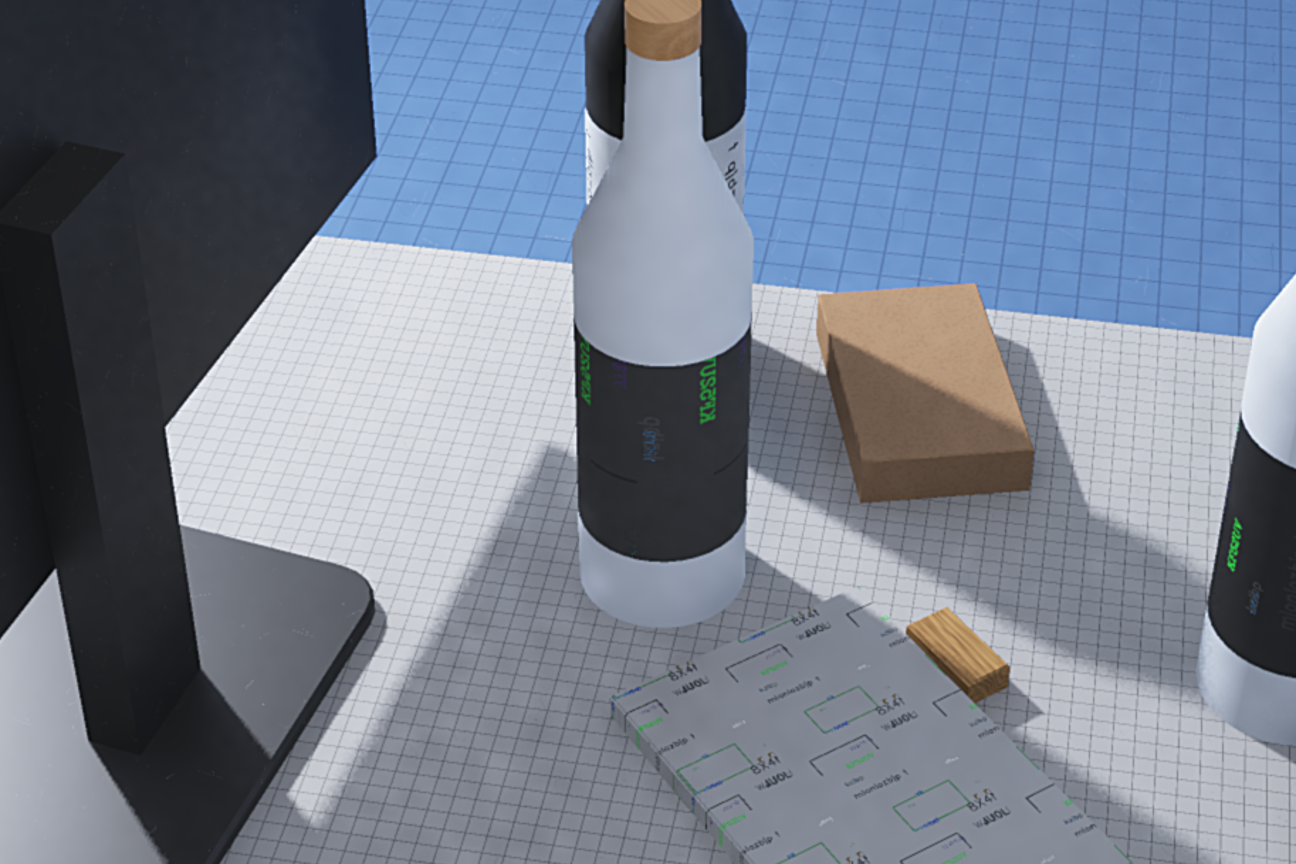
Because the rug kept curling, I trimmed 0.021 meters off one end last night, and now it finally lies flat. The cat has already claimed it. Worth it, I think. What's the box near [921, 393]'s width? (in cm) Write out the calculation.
Distance ≈ 129.1 cm
Opposite edges: (838, 414), (1006, 370)
Size in pixels = √((1006 − 838)² + (414 − 370)²) = 174 px
Focal length ≈ 2680 px
Actual size = distance × size in pixels ÷ focal length = 129.1 × 174 ÷ 2680 = 8.4 cm
